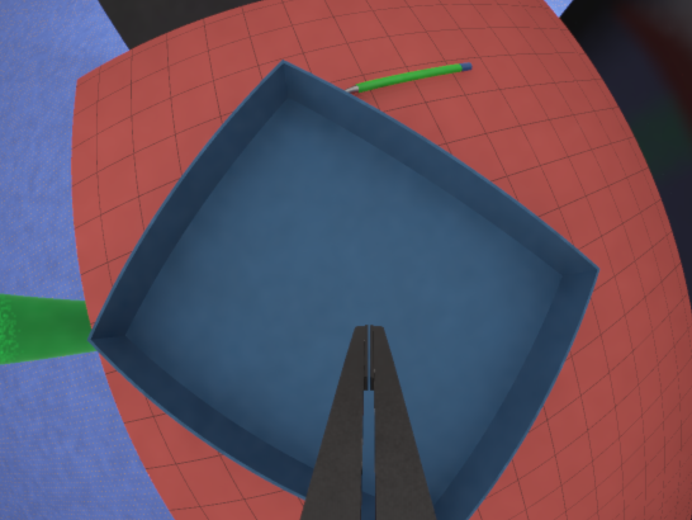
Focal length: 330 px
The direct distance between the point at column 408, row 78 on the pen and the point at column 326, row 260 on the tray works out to 16.2 centimetres.
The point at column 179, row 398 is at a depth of 18 centimetres.
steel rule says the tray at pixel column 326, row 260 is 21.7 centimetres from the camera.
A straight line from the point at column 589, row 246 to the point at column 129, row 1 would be 66.1 centimetres long.
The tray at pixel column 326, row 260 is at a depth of 21.7 centimetres.
